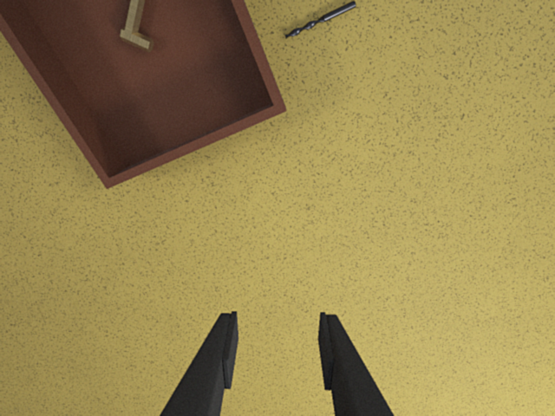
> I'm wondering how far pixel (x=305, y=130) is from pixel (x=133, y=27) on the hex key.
Around 6 inches
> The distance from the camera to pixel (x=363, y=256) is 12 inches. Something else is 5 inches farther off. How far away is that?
17 inches
